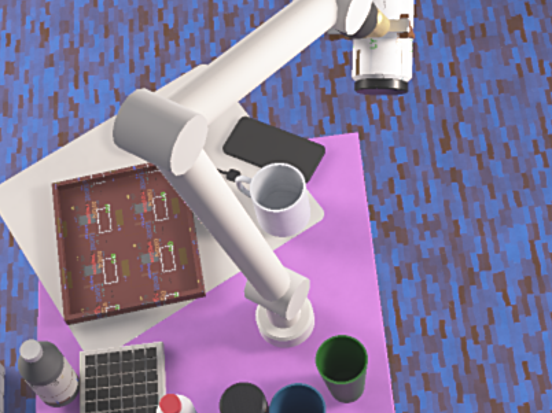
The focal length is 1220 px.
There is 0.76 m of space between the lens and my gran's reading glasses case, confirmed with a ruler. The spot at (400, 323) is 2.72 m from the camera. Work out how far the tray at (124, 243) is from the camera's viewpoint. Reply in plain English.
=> It's 1.95 m away.
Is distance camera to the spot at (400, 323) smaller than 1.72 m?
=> no
